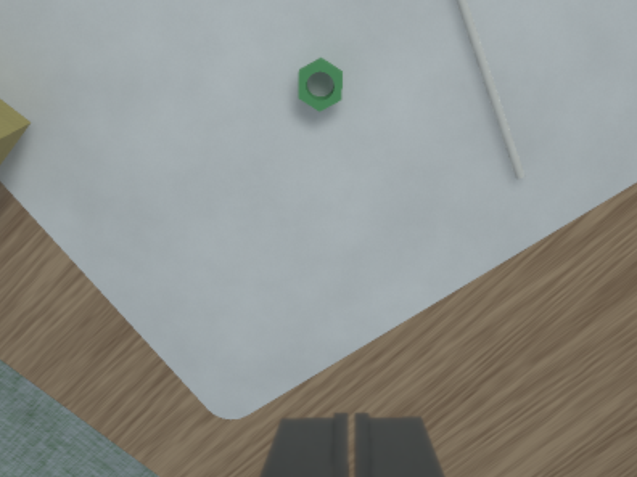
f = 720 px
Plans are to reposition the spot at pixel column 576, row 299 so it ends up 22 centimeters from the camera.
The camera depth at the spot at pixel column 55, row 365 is 38.1 centimeters.
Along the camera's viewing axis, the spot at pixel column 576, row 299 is 36.4 centimeters out.
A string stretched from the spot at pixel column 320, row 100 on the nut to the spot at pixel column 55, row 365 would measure 19.9 centimeters.
